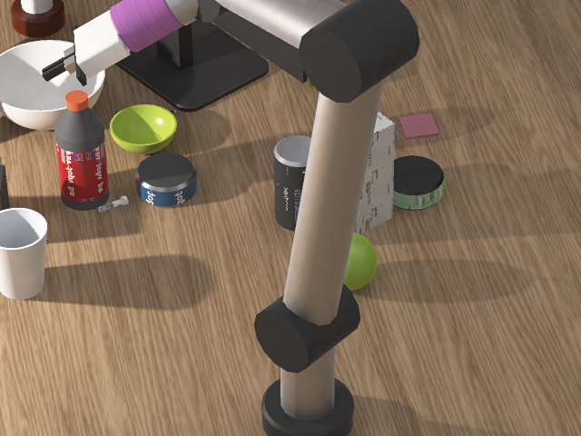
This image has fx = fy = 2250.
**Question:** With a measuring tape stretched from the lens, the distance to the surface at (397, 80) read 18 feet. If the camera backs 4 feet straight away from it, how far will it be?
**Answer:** 22 feet.

